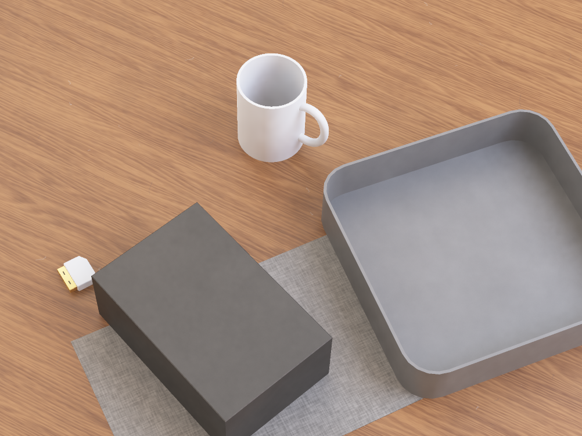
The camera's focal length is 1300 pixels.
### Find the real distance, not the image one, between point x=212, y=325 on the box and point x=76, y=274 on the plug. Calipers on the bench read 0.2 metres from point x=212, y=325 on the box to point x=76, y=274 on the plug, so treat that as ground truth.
Based on your figure, 0.2 metres.

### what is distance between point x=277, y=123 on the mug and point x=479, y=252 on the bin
0.27 metres

